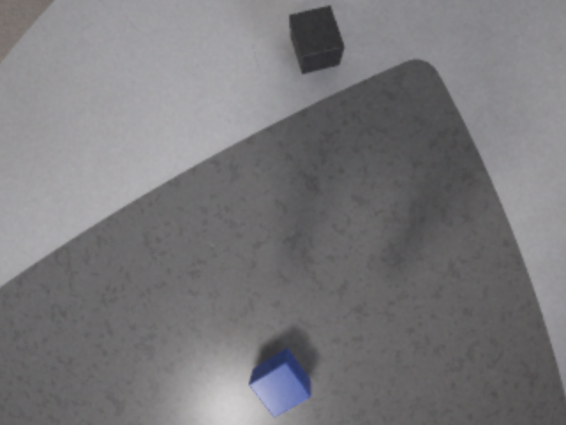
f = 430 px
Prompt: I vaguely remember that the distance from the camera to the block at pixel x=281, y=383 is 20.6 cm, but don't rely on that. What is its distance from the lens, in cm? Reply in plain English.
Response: The range from the camera to the block at pixel x=281, y=383 is 20.9 cm.

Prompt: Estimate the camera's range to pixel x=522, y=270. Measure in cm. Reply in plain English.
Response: The distance between the lens and pixel x=522, y=270 is 22.6 cm.

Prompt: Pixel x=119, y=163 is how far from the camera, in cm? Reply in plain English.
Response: Pixel x=119, y=163 has a depth from the camera of 23.5 cm.

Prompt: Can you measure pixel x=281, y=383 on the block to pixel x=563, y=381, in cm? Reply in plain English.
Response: The Euclidean distance from pixel x=281, y=383 on the block to pixel x=563, y=381 measures 18.8 cm.

